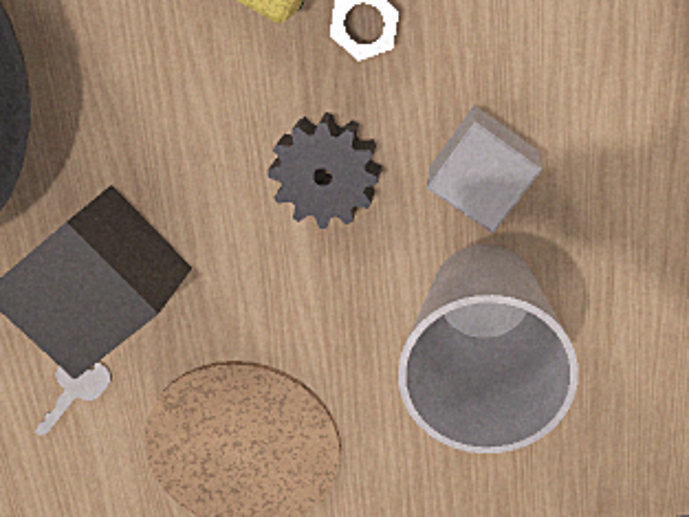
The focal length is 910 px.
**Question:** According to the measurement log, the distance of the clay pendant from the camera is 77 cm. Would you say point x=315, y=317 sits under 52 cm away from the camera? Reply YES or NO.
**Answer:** YES

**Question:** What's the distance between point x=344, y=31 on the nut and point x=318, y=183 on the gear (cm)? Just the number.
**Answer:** 6.5

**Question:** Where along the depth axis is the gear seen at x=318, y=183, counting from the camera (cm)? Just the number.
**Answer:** 40.1

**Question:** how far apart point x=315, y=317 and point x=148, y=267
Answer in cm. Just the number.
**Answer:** 8.2

